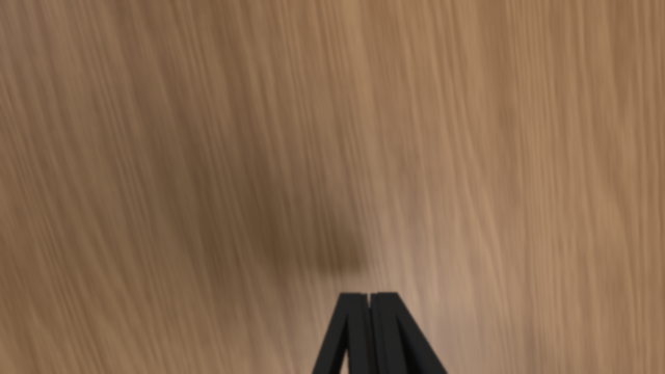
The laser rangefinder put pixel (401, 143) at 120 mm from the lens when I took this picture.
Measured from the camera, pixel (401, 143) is 120 mm away.
